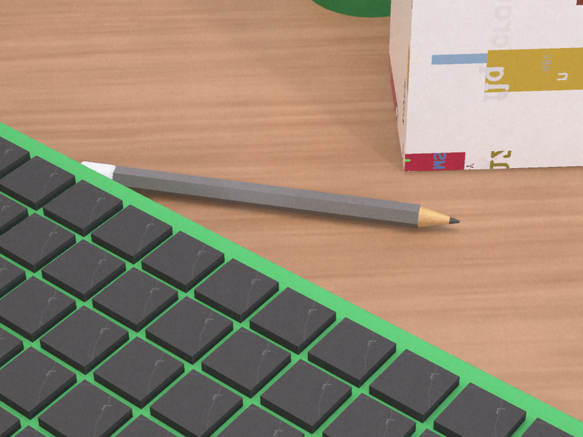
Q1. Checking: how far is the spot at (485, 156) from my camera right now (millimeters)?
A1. The spot at (485, 156) sits about 438mm away.

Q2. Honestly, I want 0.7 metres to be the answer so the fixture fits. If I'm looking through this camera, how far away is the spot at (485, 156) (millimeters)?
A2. The depth is 438mm.

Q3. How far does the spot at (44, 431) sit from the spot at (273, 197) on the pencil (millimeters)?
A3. Roughly 113mm in a straight line.

